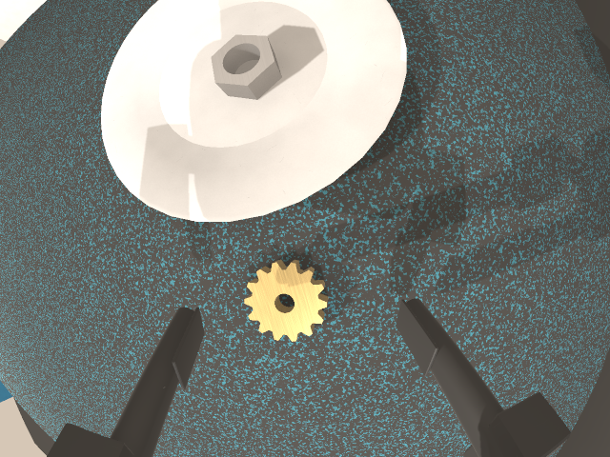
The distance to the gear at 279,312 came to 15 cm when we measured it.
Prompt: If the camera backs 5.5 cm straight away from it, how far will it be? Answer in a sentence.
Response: That comes to 20.5 cm.

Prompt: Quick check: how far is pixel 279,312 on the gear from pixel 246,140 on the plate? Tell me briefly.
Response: Straight line: 10.8 cm.

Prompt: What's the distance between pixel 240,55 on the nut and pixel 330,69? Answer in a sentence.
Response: It comes to 6.1 cm.

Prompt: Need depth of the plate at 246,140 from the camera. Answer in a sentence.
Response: That's 16 cm.

